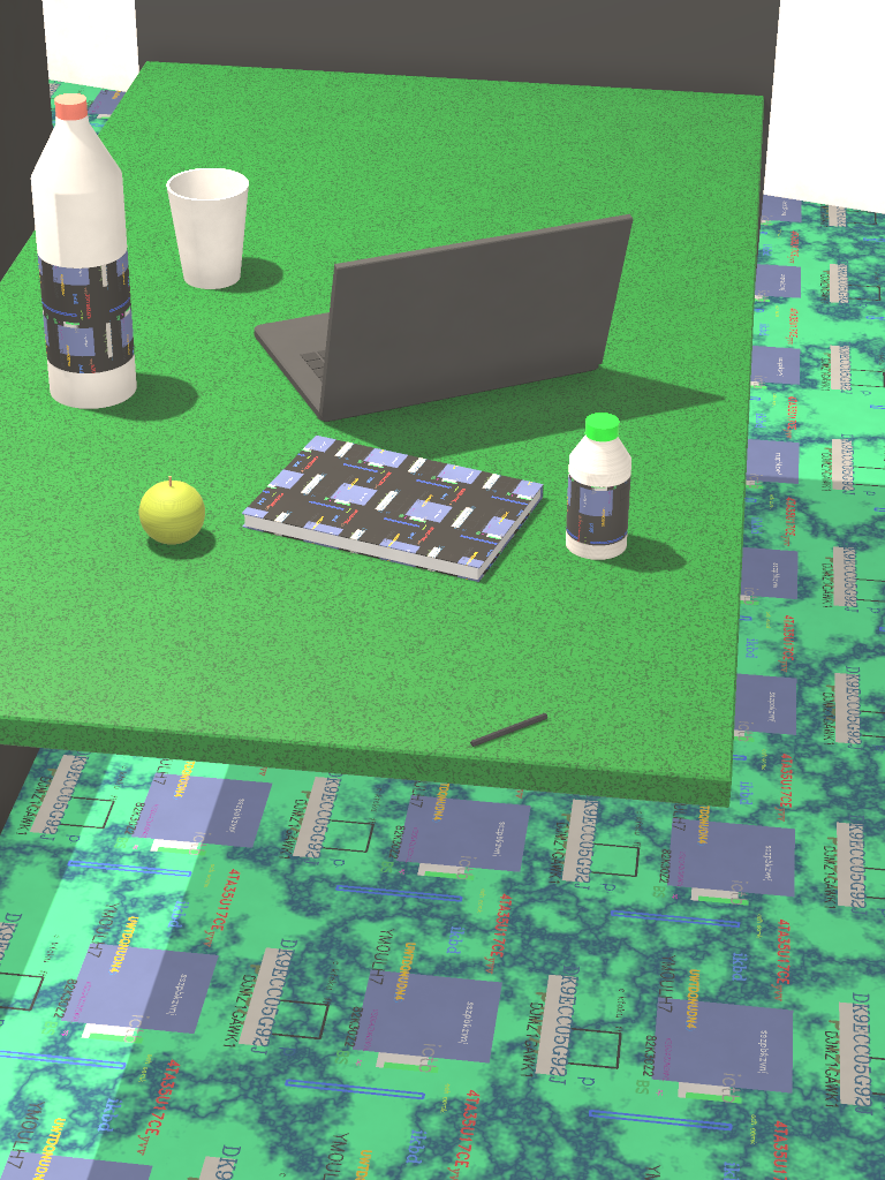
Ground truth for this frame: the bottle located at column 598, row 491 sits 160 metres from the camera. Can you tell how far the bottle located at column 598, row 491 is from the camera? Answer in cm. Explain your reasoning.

160 metres can't be right, so I'll go by the picture.
Real size ≈ 13.6 cm
Endpoints: (595, 559), (602, 413)
Apparent size = √((602 - 595)² + (559 - 413)²) = 146 px
Focal length ≈ 2390 px
Distance = focal length × real size / apparent size = 2390 × 13.6 / 146 = 222.6 cm
